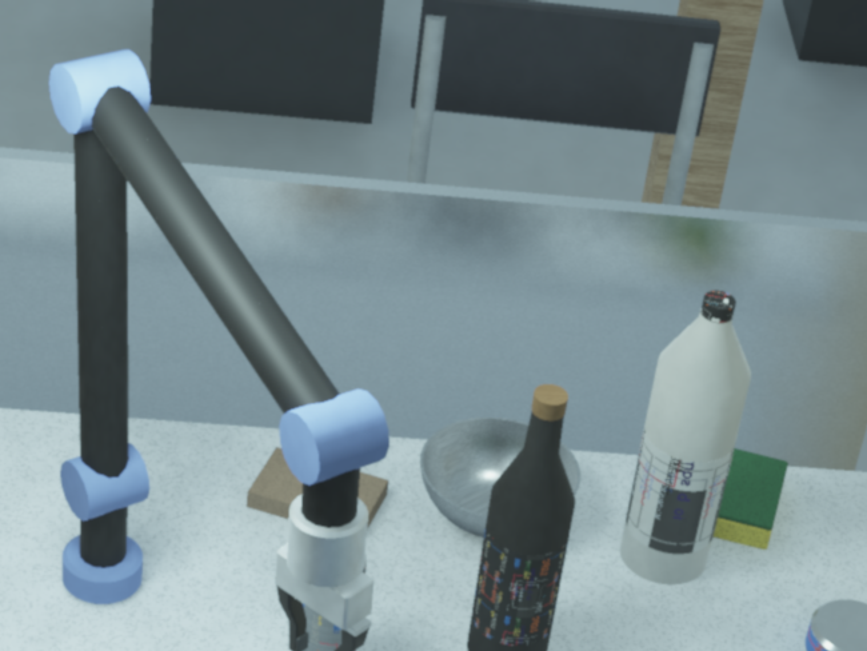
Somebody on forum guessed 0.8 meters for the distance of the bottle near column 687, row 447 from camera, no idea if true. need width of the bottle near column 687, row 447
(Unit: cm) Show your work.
Distance from the camera ≈ 226.1 cm
Endpoints: (644, 427), (734, 446)
Size in the image = √((734 − 644)² + (446 − 427)²) = 92 px
Focal length ≈ 2390 px
Actual size = distance from the camera × size in the image ÷ focal length = 226.1 × 92 ÷ 2390 = 8.7 cm
